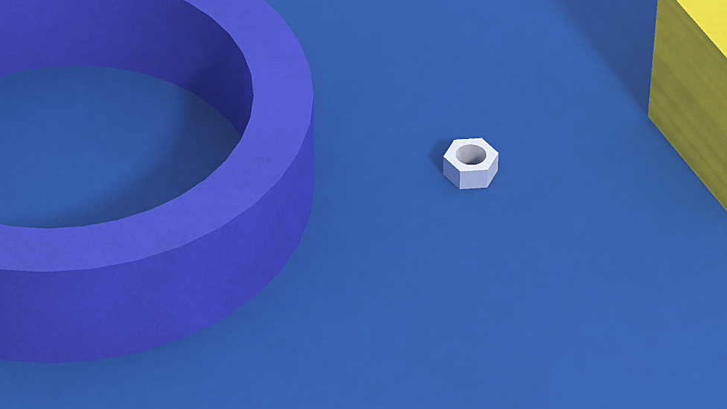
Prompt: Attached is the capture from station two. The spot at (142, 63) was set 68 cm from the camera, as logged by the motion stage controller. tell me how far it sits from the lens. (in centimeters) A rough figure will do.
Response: 68 cm

